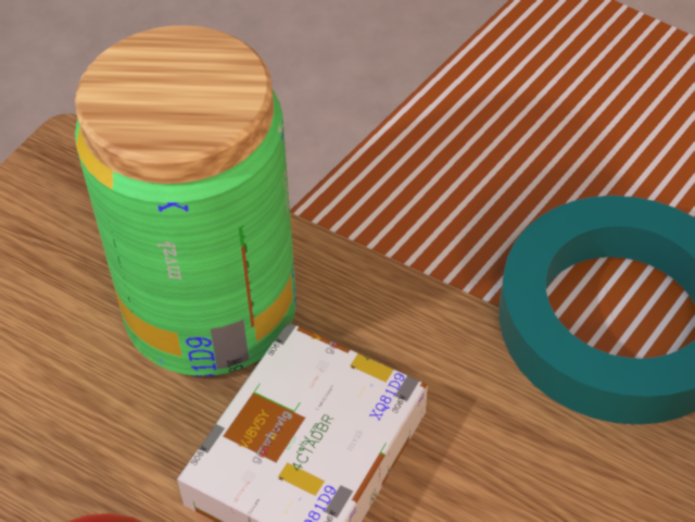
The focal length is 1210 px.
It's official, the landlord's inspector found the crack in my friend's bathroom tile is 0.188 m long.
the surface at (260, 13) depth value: 2.049 m
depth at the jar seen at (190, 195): 0.461 m
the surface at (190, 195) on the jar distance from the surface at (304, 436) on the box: 0.12 m
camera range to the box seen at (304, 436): 0.514 m
